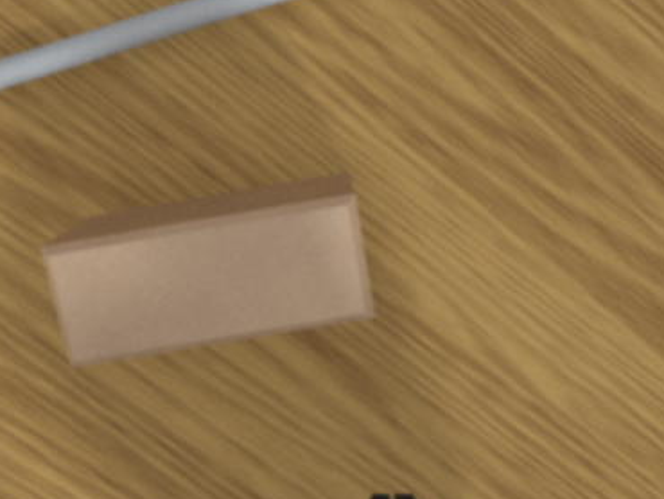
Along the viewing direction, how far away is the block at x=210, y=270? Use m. About 0.137 m
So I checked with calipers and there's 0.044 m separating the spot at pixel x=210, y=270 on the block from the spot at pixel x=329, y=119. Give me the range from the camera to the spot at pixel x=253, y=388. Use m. About 0.176 m
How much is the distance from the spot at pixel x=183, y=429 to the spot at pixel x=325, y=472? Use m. About 0.032 m
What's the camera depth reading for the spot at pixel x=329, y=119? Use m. About 0.164 m
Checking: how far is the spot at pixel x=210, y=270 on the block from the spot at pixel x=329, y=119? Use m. 0.044 m
